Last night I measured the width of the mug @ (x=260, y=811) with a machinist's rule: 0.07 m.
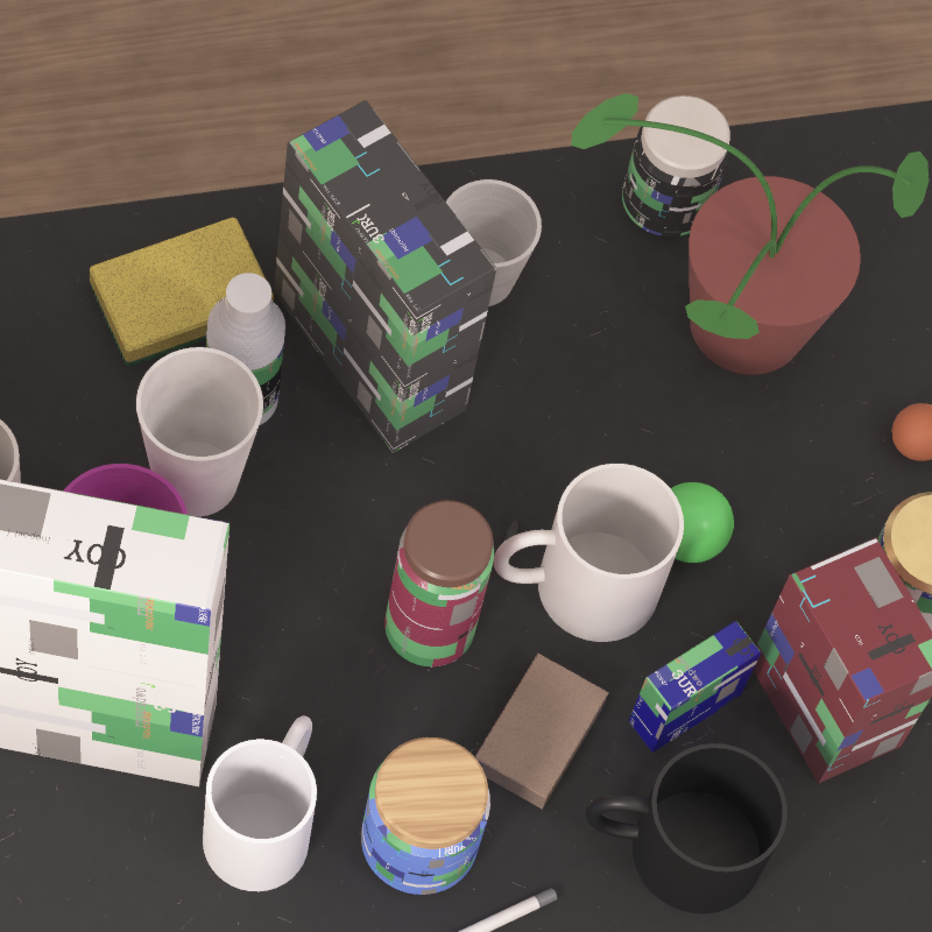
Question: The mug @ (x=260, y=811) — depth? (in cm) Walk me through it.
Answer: Actual span ~ 7.0 cm (given)
Endpoints: (205, 798), (313, 806)
Span in the image = sqrt((313 - 205)**2 + (806 - 798)**2) = 108 px
Focal length ~ 3220 px
Distance = focal length * actual span / span in the image = 3220 * 7.0 / 108 = 208.7 cm
